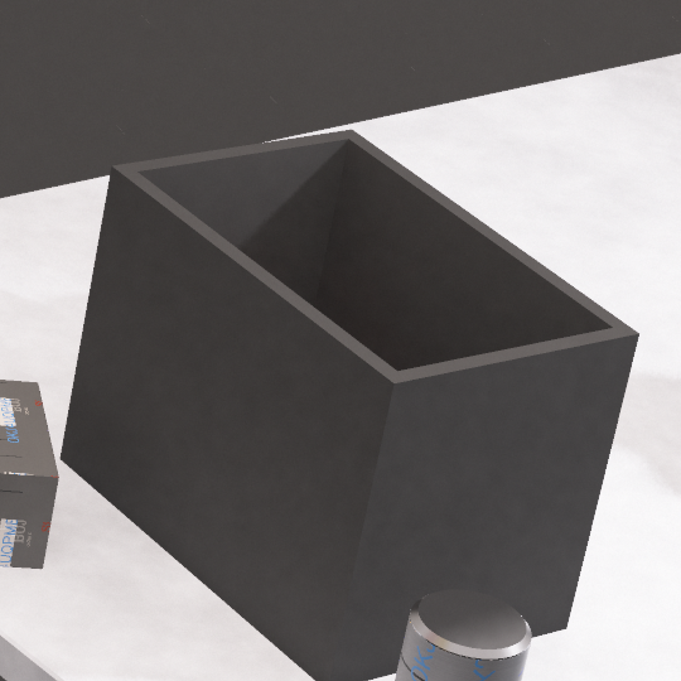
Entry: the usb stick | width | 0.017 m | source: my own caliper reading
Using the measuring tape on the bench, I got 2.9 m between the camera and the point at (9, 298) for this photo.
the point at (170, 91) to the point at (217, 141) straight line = 0.14 m
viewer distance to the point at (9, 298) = 2.9 m
